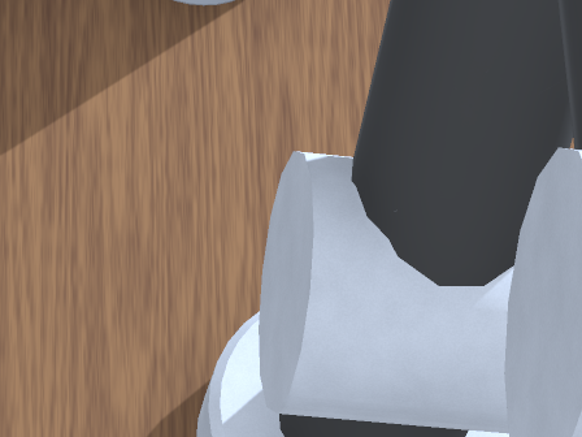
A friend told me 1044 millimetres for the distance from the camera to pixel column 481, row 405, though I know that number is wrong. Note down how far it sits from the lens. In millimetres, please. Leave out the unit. 1289
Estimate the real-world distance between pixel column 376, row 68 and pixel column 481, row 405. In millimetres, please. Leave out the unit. 135
